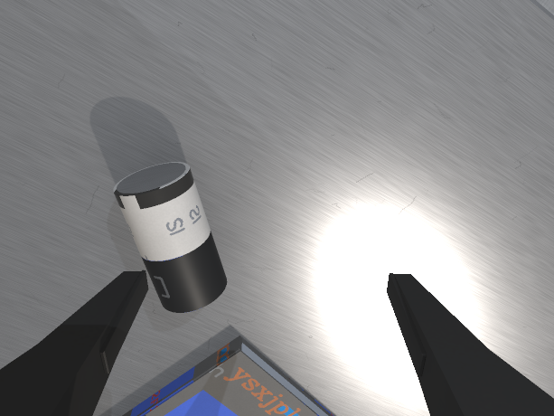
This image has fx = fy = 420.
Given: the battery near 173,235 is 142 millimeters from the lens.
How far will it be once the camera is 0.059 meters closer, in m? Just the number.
0.083
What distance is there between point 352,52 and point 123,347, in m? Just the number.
0.161
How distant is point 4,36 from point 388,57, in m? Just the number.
0.126
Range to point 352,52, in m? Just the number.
0.143
